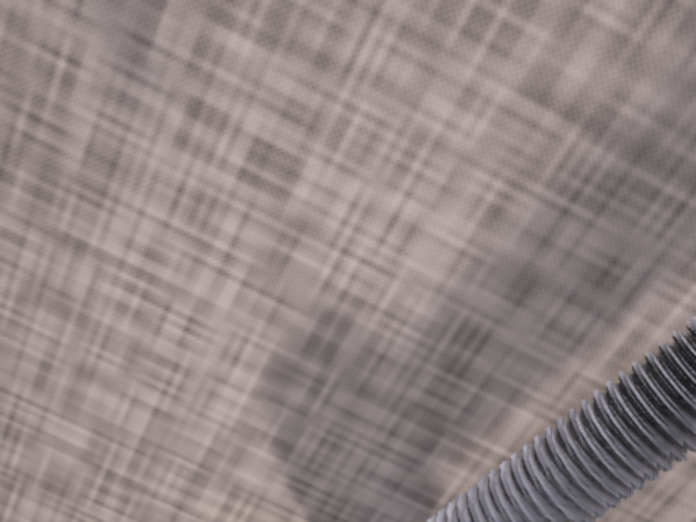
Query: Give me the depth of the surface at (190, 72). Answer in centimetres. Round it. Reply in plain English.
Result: It's 13 cm away.
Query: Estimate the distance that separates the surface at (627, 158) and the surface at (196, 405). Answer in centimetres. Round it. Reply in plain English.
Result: Straight line: 11 cm.
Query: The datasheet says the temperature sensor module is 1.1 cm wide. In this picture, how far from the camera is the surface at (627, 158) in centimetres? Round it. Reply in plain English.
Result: It's about 13 cm away.
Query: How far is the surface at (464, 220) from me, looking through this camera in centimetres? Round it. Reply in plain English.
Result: I'd say 14 cm.
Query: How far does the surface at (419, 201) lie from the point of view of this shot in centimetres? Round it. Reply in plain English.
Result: Estimated at 14 cm.
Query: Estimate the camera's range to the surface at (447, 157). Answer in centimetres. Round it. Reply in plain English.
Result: Roughly 13 cm.
